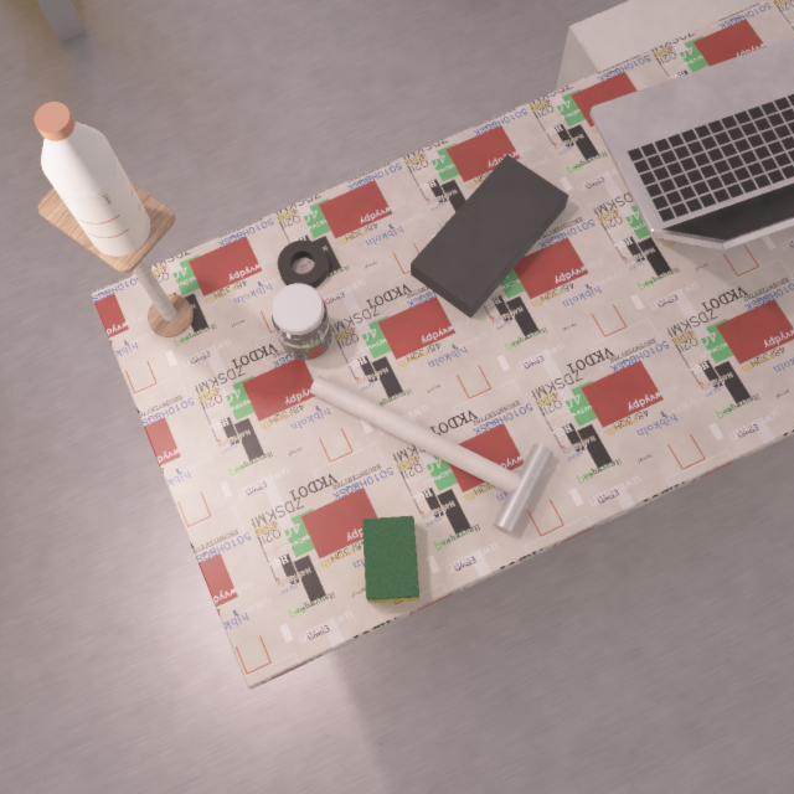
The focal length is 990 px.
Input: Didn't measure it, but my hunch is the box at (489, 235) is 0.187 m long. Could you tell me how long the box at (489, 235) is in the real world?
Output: Approximately 0.207 m
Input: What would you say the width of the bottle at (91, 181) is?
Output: Approximately 0.059 m
